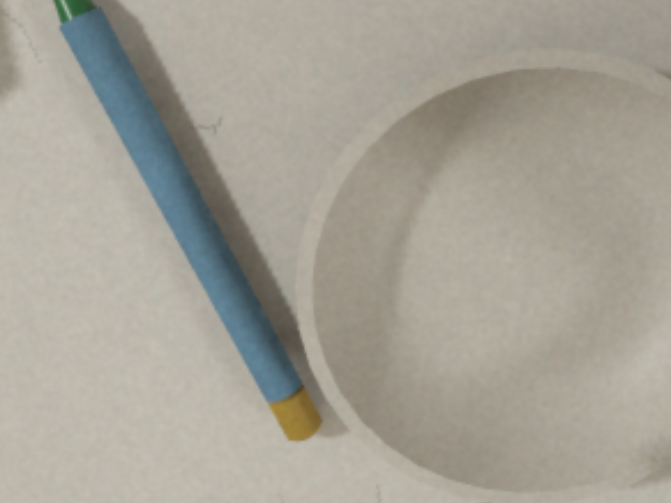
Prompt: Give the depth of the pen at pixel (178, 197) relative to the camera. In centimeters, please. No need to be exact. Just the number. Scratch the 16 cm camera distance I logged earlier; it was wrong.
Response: 18

